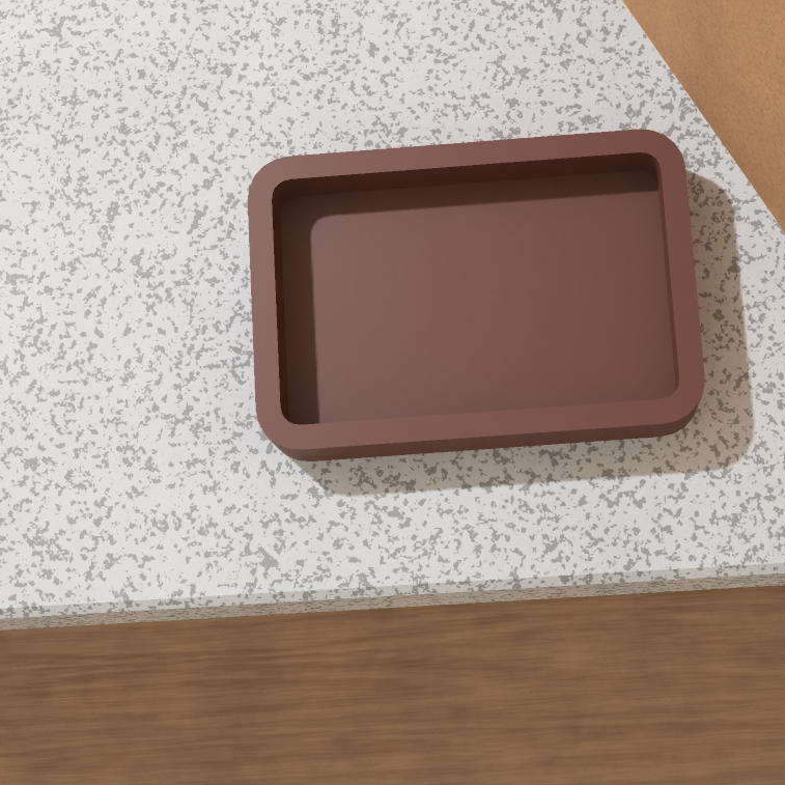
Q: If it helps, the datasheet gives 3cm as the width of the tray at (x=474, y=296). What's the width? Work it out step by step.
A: Real size = 3.0 cm, as given
Answer: 3.0 cm
